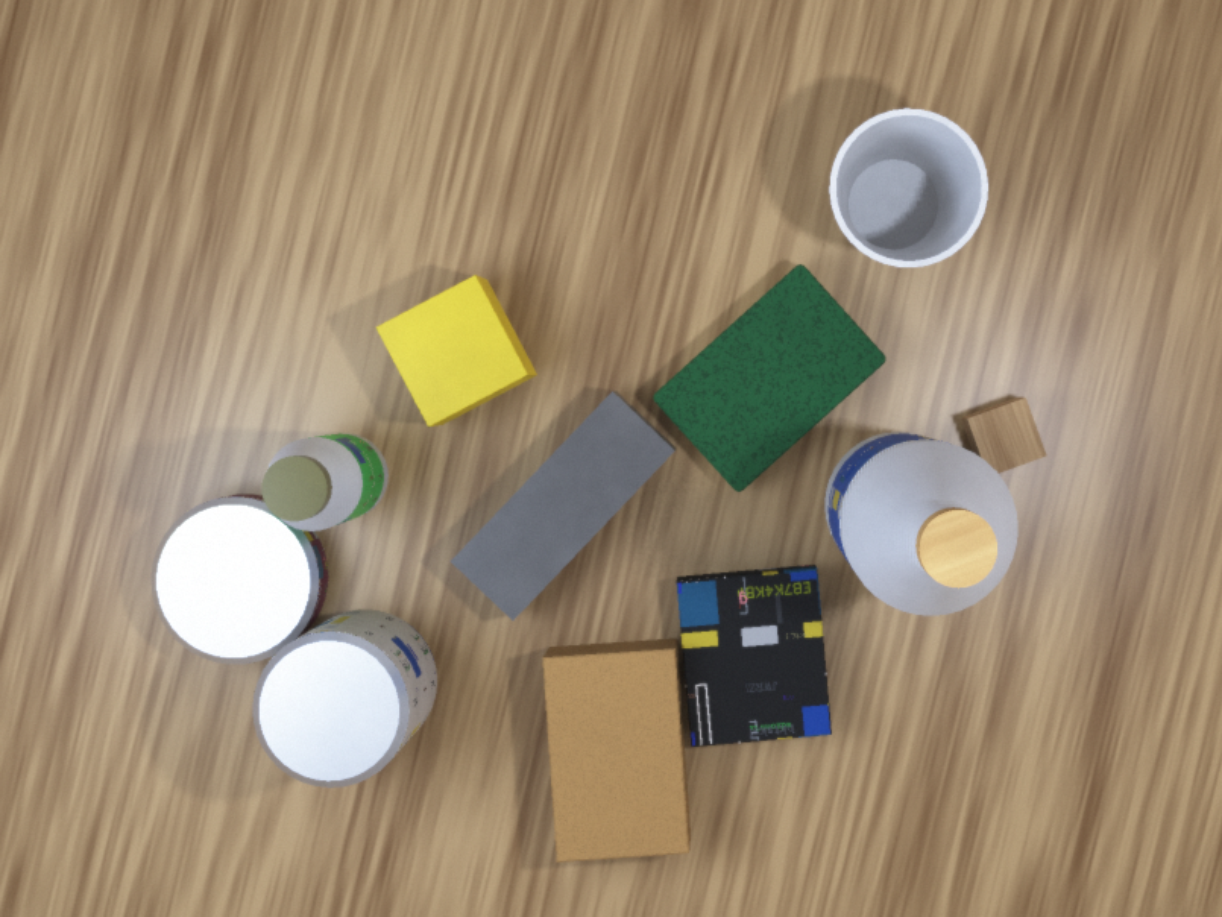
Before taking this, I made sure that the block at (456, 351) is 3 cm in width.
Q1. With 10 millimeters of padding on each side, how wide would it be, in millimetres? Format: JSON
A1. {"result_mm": 50}

